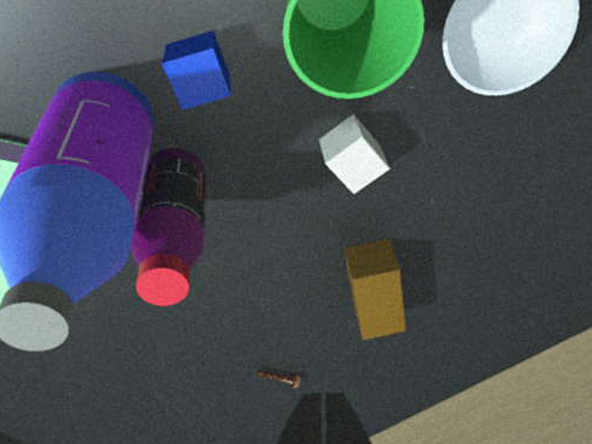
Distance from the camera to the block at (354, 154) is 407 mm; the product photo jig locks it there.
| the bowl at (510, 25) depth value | 394 mm |
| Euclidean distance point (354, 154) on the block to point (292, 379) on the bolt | 284 mm |
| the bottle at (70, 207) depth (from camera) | 281 mm |
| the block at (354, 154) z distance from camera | 407 mm |
